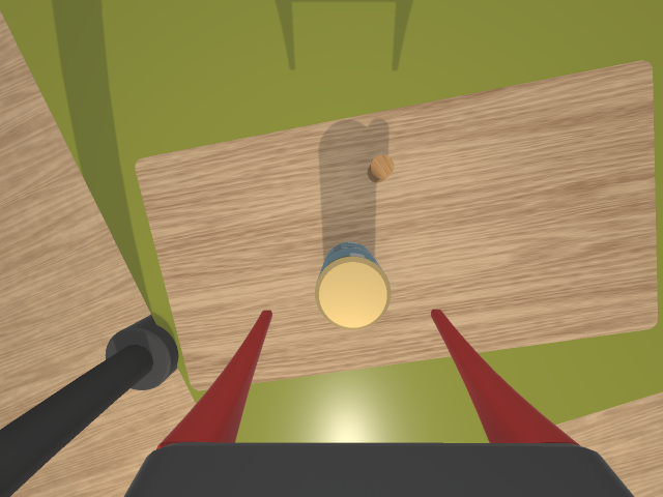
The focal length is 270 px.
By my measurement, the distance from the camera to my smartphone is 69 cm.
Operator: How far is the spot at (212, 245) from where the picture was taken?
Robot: About 35 cm from the camera.
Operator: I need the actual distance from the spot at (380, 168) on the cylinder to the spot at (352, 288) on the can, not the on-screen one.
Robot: That's roughly 14 cm.
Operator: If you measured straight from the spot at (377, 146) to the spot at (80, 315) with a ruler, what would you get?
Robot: About 133 cm.
